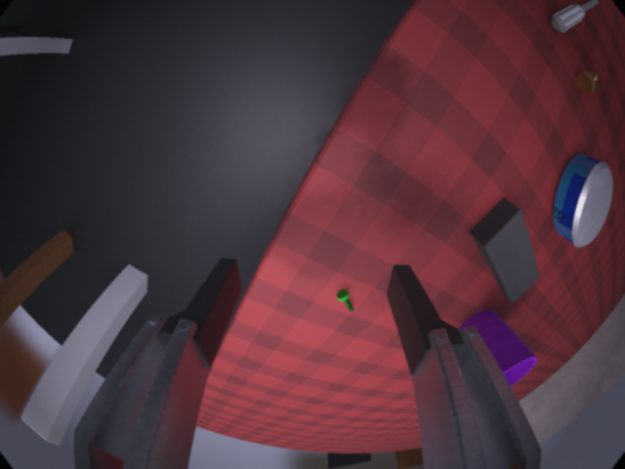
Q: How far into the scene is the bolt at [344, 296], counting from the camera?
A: The bolt at [344, 296] sits about 167 millimetres away.
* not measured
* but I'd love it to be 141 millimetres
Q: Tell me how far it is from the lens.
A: That's 167 millimetres.
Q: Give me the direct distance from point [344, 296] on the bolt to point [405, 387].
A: approx 226 millimetres
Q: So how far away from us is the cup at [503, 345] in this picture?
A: The cup at [503, 345] sits about 145 millimetres away.
